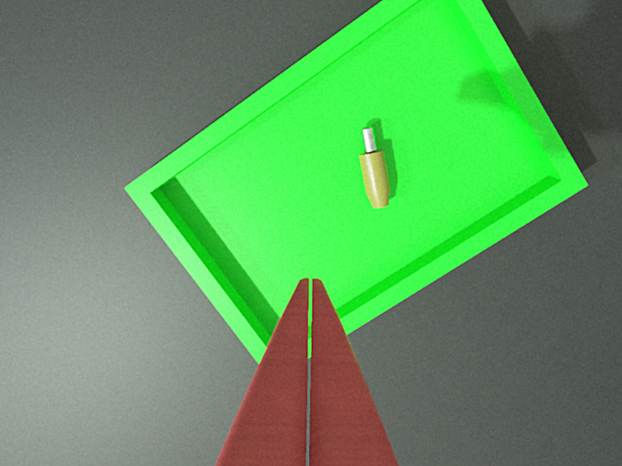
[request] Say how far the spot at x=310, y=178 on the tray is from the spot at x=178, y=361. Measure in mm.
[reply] About 113 mm
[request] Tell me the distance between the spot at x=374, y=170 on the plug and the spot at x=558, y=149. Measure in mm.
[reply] About 75 mm
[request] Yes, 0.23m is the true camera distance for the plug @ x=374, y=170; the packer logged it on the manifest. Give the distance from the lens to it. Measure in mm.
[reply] 230 mm
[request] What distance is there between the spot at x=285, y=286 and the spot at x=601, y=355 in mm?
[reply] About 156 mm
